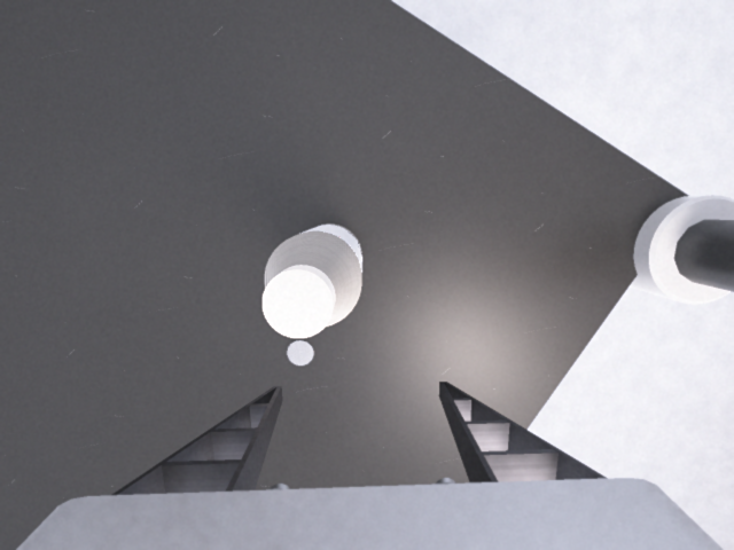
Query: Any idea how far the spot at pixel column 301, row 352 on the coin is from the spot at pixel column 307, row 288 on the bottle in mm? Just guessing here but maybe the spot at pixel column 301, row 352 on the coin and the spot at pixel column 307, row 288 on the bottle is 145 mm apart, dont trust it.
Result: ~187 mm
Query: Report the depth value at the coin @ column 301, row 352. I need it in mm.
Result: ~326 mm
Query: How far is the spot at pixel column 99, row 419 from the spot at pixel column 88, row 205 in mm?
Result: ~196 mm
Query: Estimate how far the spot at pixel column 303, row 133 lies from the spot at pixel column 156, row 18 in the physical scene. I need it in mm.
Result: ~137 mm
